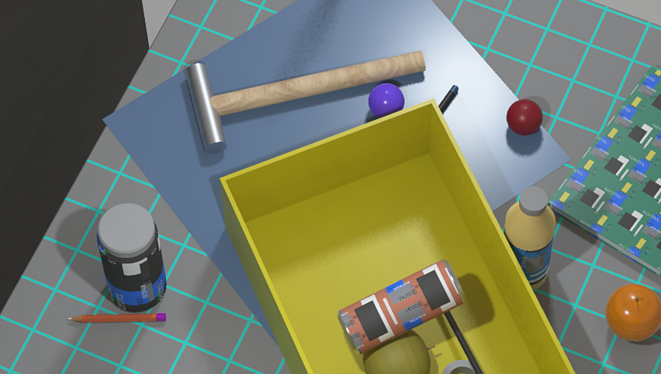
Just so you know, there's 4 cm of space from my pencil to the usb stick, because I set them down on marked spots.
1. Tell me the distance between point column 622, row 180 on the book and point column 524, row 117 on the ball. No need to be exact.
13 cm
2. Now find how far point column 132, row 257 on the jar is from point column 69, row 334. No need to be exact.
16 cm
